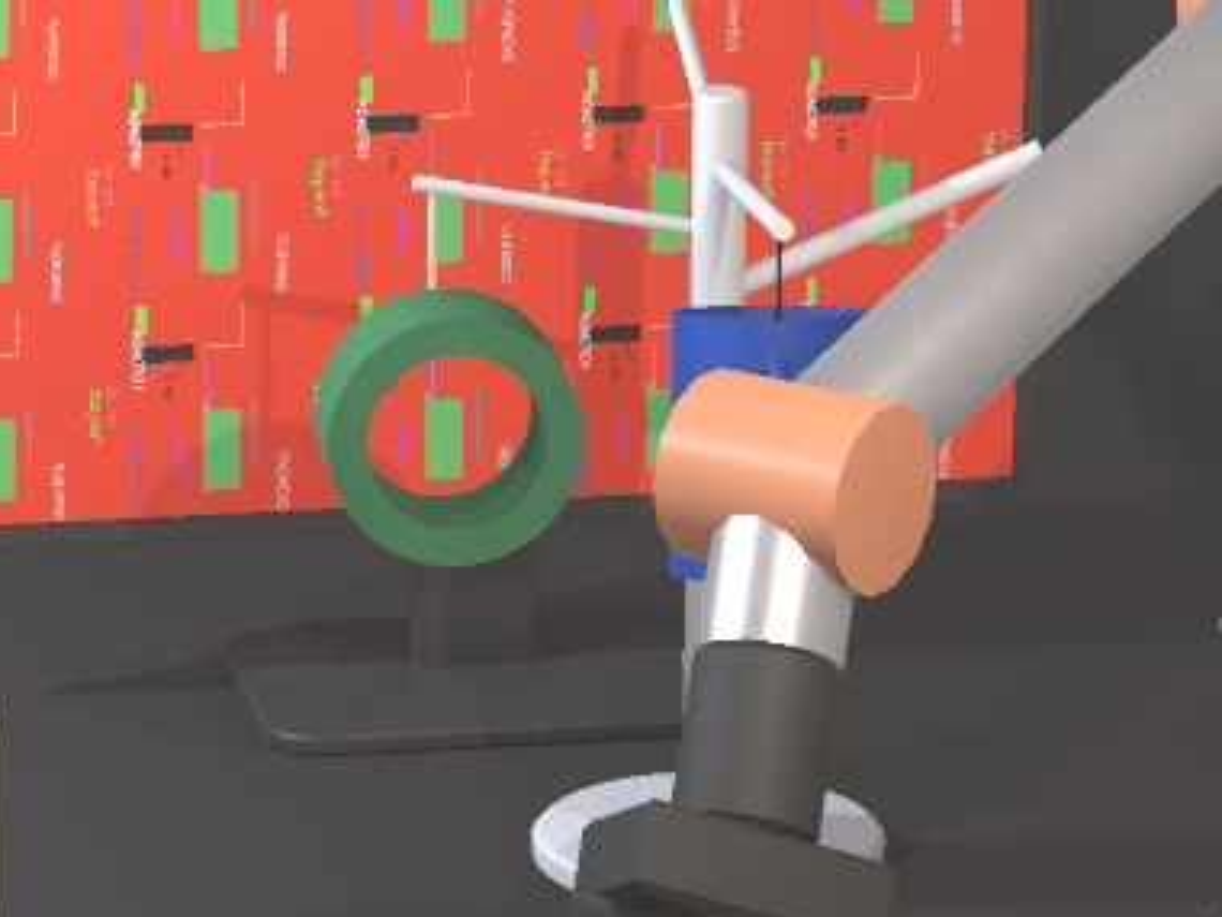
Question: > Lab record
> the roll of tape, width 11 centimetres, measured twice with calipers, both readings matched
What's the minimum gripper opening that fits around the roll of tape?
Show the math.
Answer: True size = 11.0 cm, as given
No estimate is needed, so the answer is 11.0 cm.
